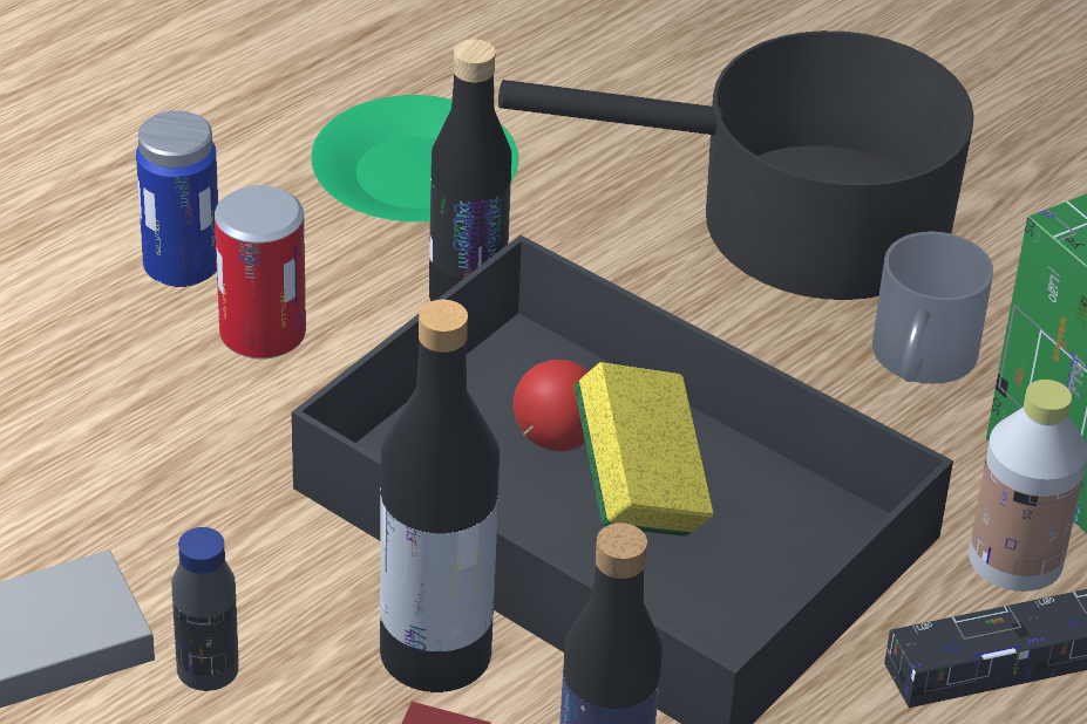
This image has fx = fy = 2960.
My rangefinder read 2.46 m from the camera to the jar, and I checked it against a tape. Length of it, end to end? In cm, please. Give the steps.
Distance from the camera ≈ 246.0 cm (given)
Opposite edges: (174, 110), (181, 286)
Apparent size = √((181 − 174)² + (286 − 110)²) = 176 px
Physical size = distance from the camera × apparent size ÷ focal length = 246.0 × 176 ÷ 2960 = 14.6 cm
